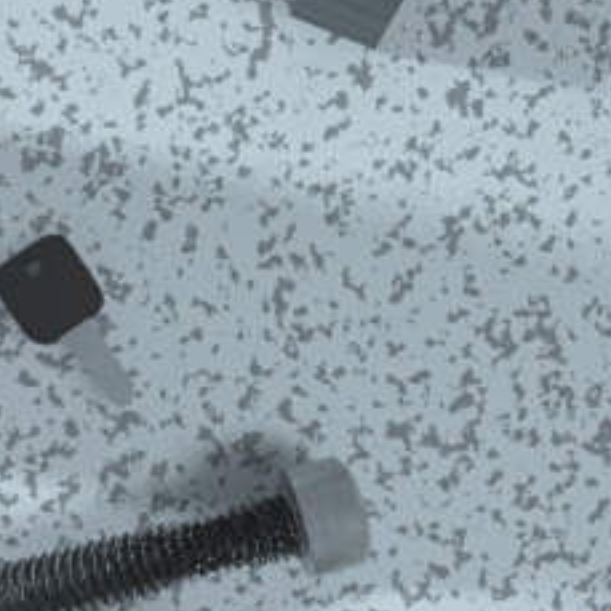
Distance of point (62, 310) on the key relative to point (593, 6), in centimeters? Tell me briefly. Just about 13.7 centimetres.
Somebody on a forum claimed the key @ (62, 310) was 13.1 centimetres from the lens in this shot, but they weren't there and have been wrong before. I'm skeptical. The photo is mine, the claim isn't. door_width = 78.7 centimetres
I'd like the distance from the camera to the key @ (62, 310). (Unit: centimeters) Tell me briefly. The key @ (62, 310) sits about 13.7 centimetres away.
